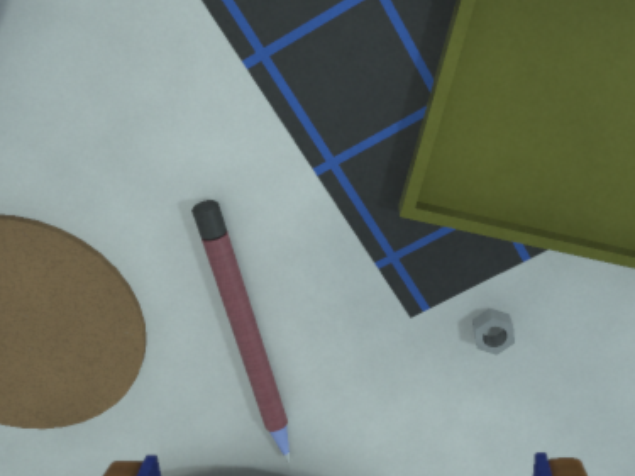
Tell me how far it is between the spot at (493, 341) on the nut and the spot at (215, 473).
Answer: 145 millimetres.
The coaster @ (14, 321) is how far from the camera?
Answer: 324 millimetres.
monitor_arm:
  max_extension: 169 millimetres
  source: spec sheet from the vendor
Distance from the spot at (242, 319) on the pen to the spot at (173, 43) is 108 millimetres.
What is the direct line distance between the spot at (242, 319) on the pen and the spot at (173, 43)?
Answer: 108 millimetres.
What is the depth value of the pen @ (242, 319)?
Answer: 311 millimetres.
